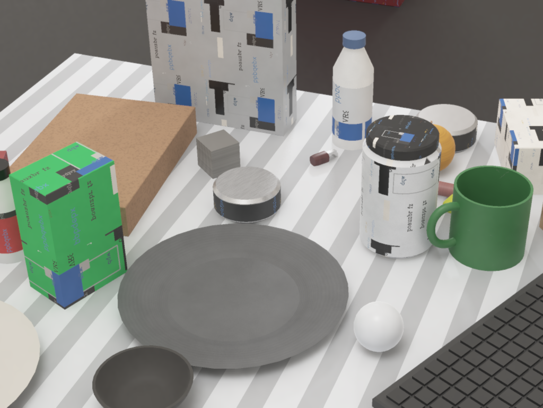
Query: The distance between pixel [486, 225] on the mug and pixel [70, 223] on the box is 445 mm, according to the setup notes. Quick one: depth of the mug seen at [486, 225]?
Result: 1112 mm
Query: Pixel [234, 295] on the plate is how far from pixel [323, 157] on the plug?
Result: 293 mm
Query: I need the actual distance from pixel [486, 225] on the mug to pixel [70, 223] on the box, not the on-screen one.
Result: 445 mm
